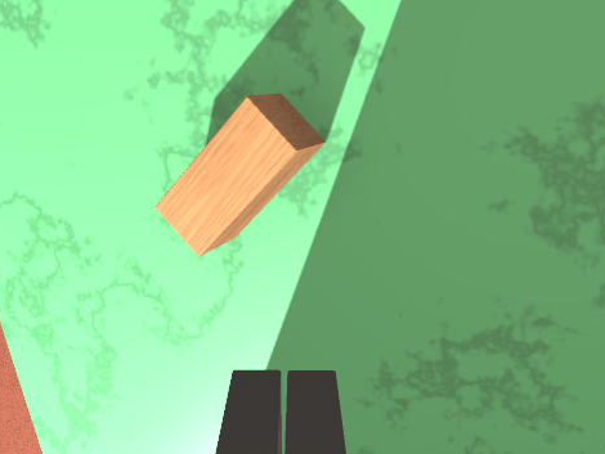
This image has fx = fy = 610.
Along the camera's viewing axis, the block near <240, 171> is 13 in out.
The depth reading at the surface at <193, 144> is 15 in.
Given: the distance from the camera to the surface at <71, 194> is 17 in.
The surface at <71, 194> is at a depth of 17 in.
